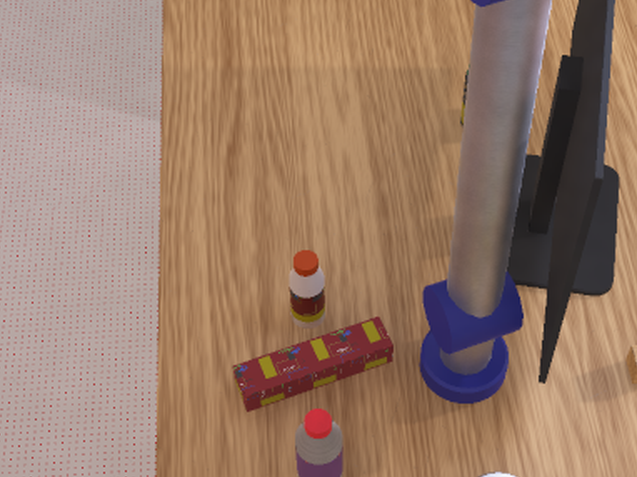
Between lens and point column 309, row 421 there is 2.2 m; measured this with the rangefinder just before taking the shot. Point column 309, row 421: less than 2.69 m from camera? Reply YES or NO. YES.
